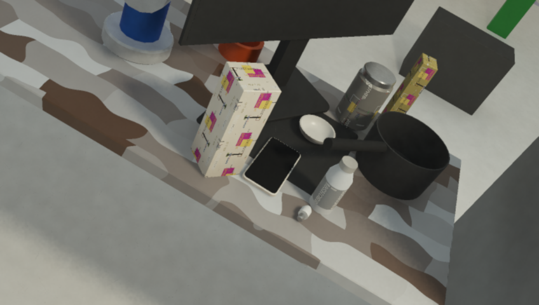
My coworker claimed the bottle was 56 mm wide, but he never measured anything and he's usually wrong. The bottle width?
45 mm
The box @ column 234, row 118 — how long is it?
214 mm
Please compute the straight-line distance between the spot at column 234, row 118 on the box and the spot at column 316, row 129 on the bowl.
344 mm
